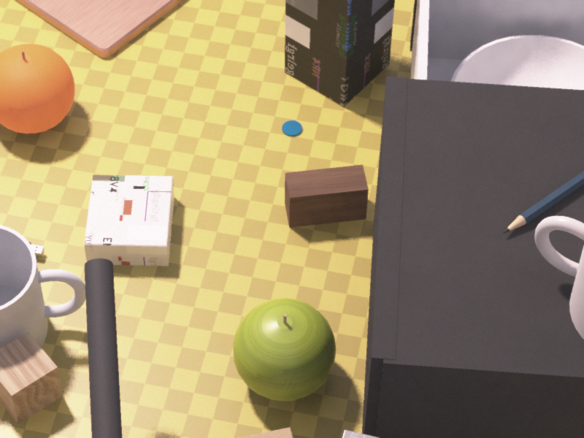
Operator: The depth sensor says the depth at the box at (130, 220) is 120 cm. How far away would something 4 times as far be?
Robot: 480 cm
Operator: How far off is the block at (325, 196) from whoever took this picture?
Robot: 121 cm
